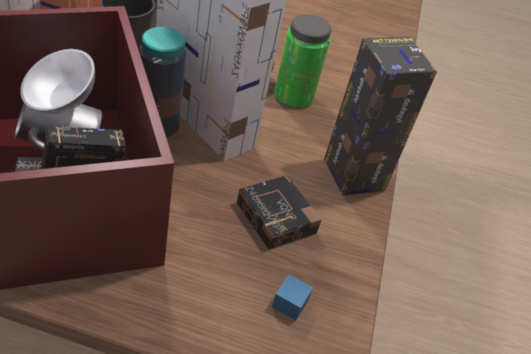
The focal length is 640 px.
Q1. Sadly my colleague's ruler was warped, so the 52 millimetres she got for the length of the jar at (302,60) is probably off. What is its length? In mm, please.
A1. 141 millimetres

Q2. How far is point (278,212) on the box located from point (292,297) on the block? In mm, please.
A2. 127 millimetres

